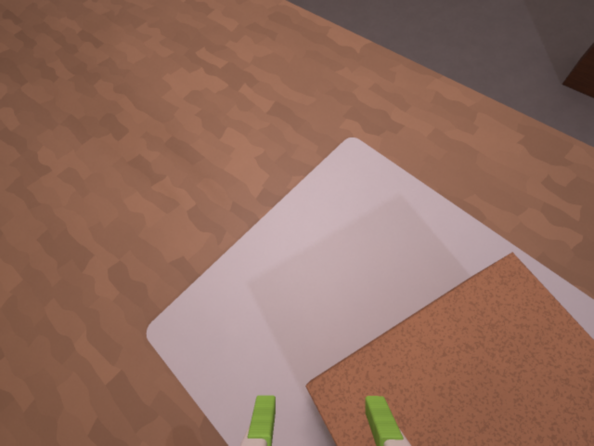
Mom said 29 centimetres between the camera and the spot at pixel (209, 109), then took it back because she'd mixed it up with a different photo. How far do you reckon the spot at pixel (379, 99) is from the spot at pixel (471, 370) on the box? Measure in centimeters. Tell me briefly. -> Just about 29.7 centimetres.
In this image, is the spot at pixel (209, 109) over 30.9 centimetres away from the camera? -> Yes
